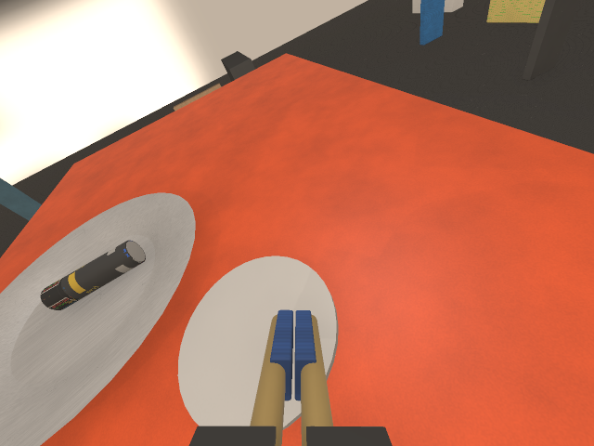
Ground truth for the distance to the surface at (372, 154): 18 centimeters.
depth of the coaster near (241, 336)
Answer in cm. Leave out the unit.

11.6

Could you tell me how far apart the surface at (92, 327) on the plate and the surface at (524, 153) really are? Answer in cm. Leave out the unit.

28.1

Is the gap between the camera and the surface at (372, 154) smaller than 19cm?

yep

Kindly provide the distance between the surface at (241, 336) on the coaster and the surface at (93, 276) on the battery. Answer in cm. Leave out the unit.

12.6

